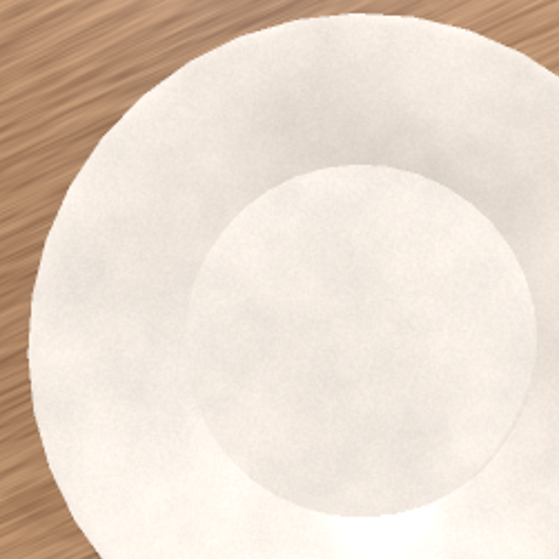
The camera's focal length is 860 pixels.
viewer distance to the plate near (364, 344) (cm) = 22
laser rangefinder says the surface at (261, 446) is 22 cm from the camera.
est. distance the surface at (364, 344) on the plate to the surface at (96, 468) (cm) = 7
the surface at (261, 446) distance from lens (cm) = 22
